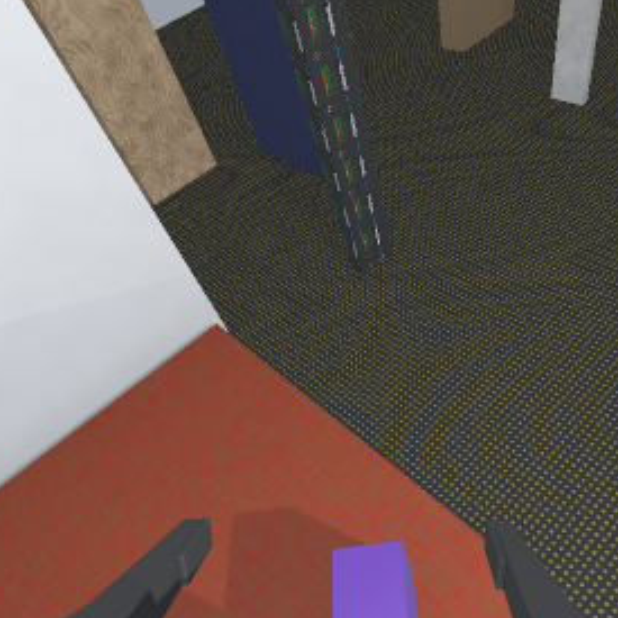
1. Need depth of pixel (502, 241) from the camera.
around 1748 mm
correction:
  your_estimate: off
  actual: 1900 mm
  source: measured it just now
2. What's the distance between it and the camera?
1900 mm
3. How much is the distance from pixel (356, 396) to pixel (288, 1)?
around 1038 mm
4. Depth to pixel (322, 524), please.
around 462 mm
